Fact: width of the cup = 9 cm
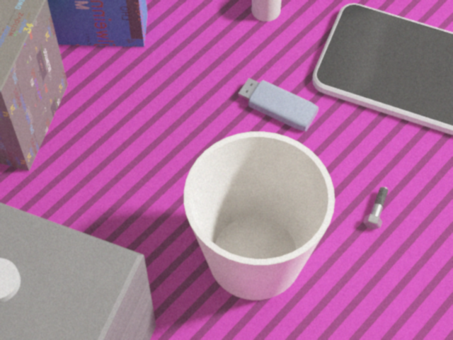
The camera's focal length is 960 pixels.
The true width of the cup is 9 cm.
